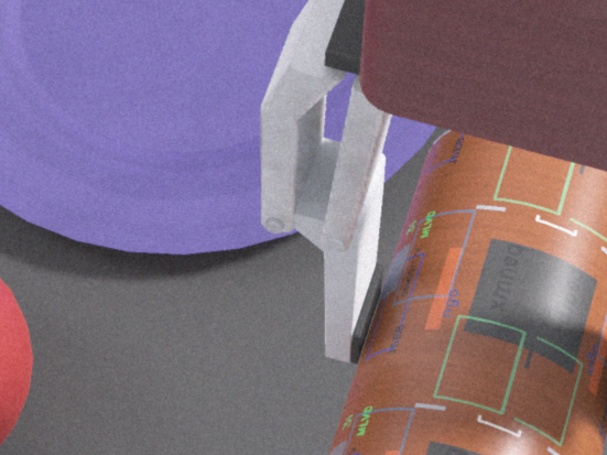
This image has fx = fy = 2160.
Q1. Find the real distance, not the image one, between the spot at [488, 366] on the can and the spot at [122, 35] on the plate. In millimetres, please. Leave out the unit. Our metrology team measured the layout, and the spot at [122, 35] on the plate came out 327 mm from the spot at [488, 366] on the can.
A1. 327

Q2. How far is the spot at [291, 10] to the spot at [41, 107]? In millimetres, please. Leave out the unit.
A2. 101

